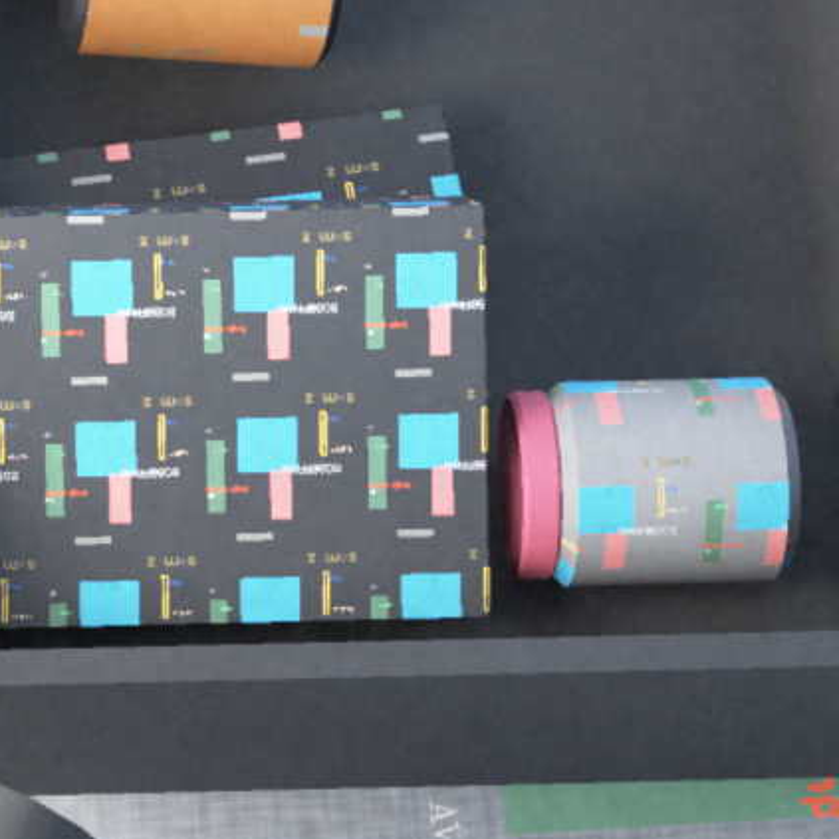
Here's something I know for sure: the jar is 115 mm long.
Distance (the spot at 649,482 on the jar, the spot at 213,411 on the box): 166 mm
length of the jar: 115 mm
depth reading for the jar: 1149 mm
